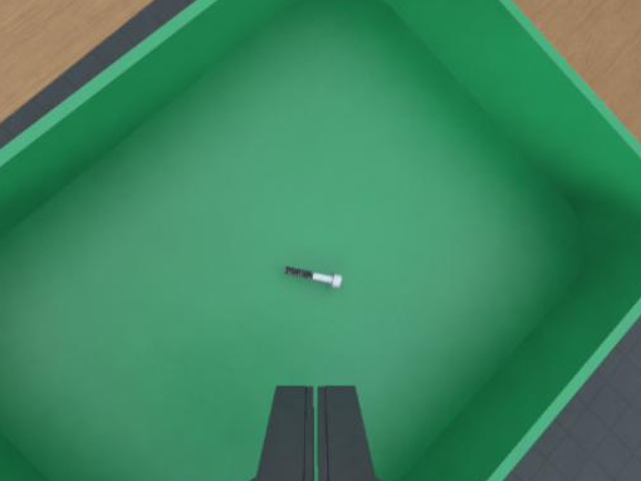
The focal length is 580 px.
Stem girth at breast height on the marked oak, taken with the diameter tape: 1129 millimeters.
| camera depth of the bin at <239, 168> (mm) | 272 |
